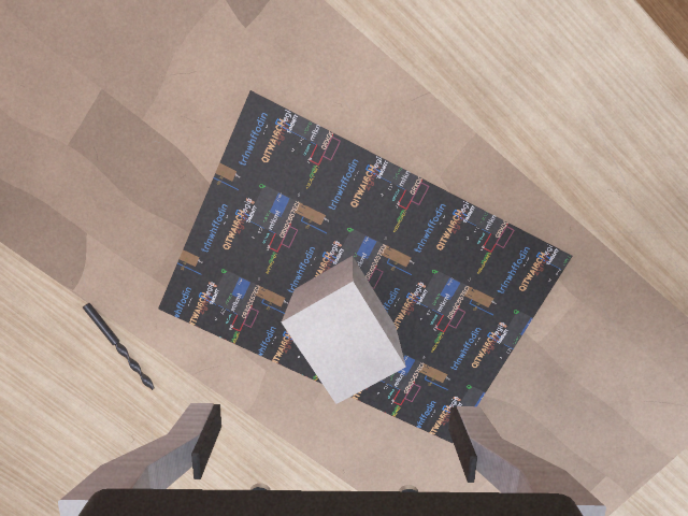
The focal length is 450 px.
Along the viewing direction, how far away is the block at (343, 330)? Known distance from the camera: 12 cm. 12 cm.
